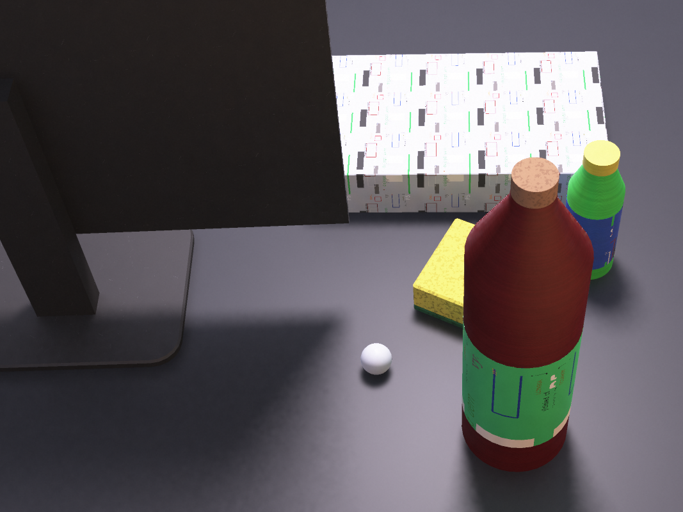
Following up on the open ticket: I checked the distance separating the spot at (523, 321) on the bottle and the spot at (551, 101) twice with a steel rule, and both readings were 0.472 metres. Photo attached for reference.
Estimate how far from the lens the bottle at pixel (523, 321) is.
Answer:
approximately 0.881 metres
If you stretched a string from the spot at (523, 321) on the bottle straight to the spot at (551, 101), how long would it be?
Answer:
0.472 metres
